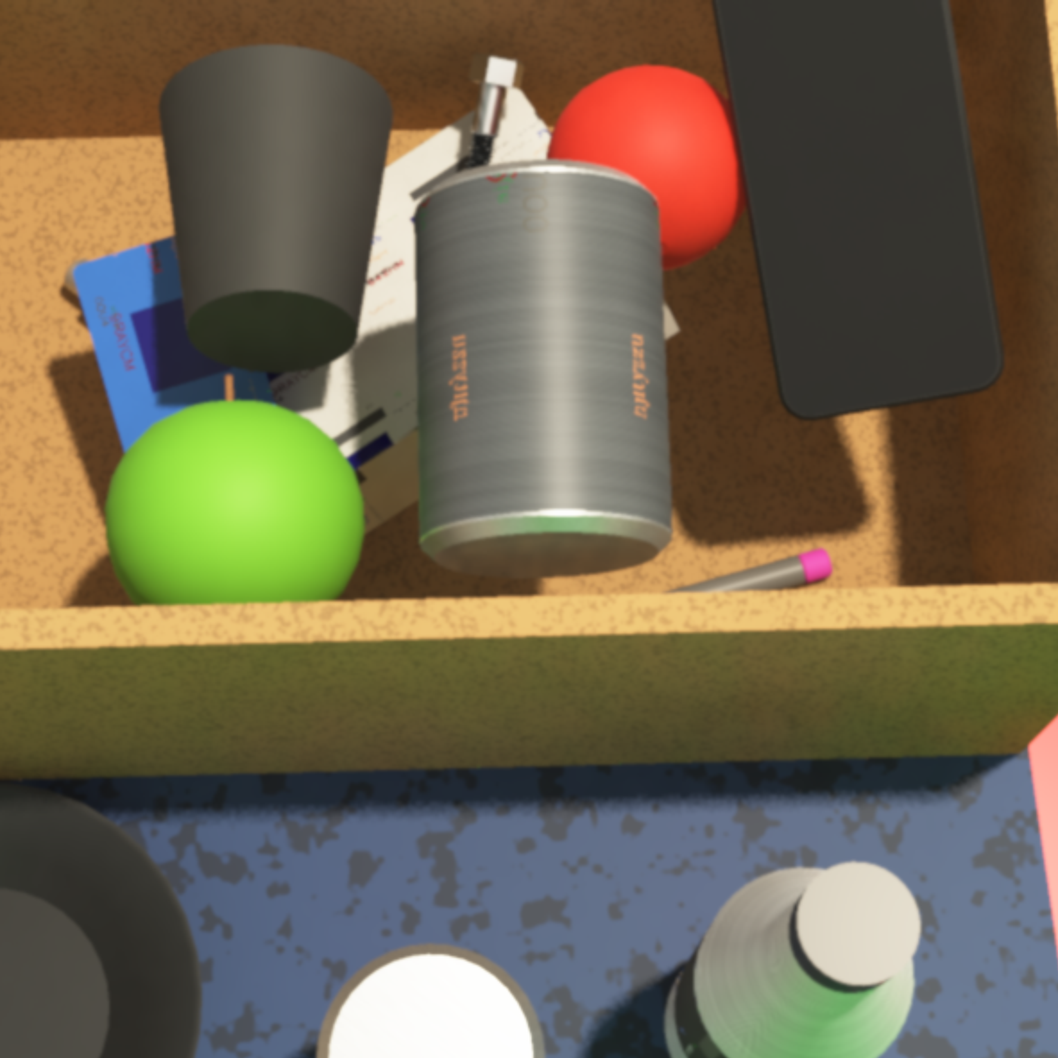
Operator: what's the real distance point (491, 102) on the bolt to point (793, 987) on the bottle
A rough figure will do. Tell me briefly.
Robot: Looks like 33 cm.
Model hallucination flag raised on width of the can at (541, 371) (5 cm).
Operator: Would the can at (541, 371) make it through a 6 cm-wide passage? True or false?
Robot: false
